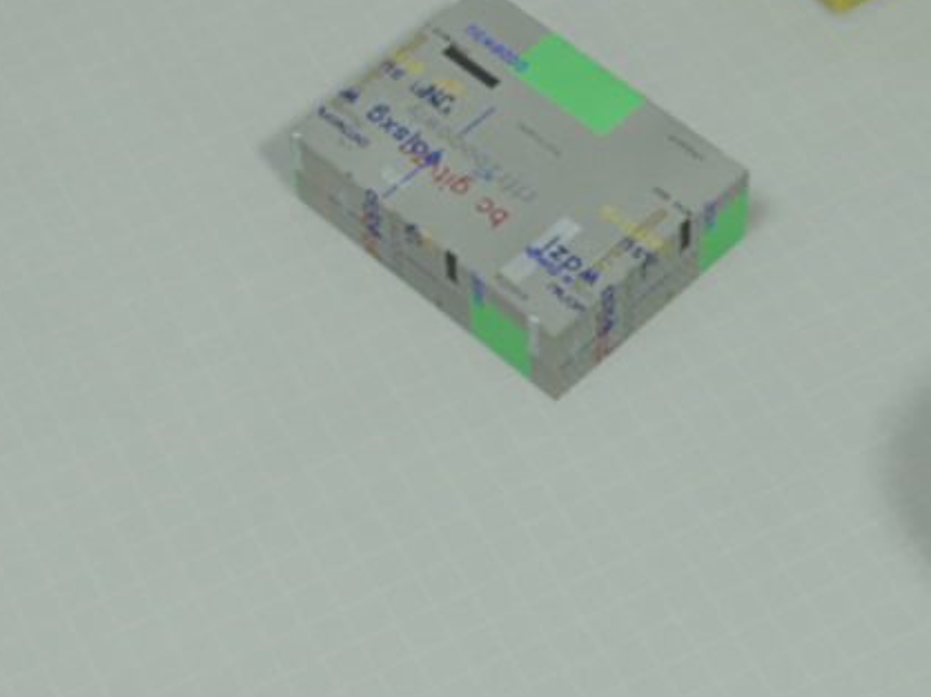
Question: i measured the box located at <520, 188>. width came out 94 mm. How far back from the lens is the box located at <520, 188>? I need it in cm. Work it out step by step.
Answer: Physical size = 9.4 cm (given)
Endpoints: (375, 67), (669, 299)
Size in pixels = sqrt((669 - 375)^2 + (299 - 67)^2) = 375 px
Focal length: about 2940 px
Distance from the camera = focal length * physical size / size in pixels = 2940 * 9.4 / 375 = 73.7 cm
